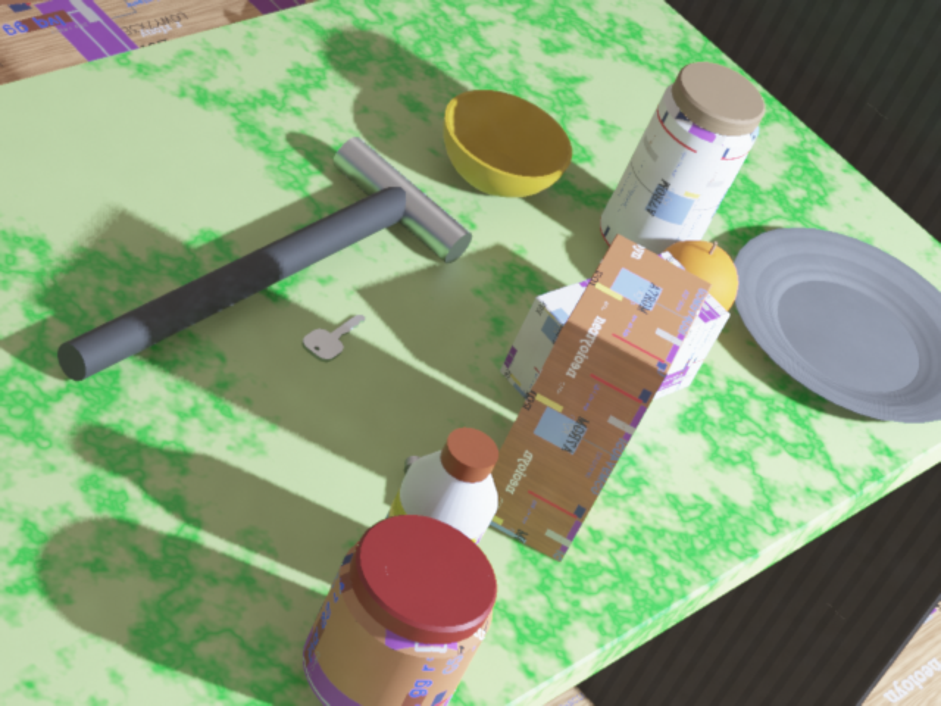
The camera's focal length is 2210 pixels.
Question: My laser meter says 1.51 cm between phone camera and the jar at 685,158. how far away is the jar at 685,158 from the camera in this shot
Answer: That 1.51 cm doesn't fit this picture. I'd estimate 1.51 metres.

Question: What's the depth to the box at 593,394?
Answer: 1.27 metres.

